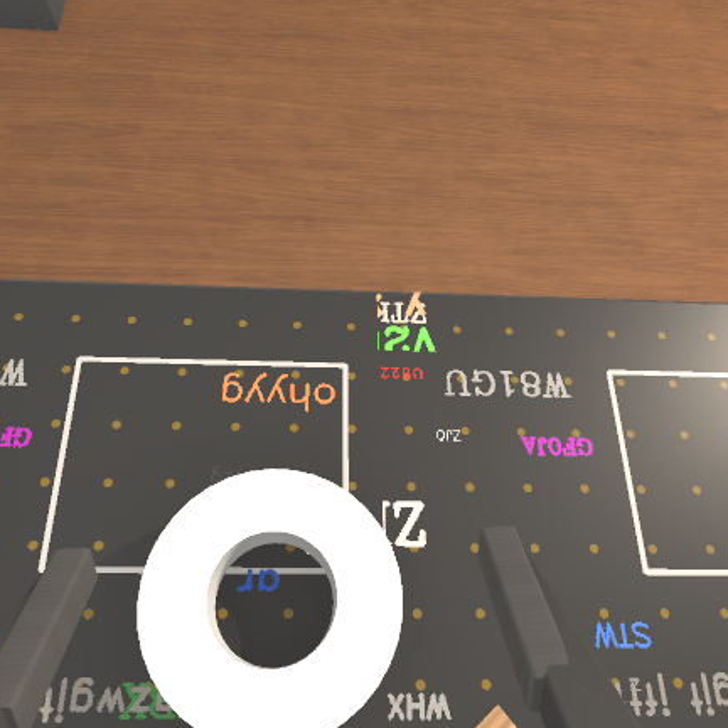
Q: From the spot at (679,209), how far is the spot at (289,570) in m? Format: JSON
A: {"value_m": 1.287}
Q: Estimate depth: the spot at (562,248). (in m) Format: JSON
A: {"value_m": 1.184}
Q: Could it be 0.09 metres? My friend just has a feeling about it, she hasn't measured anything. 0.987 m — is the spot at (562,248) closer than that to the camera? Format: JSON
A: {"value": false}
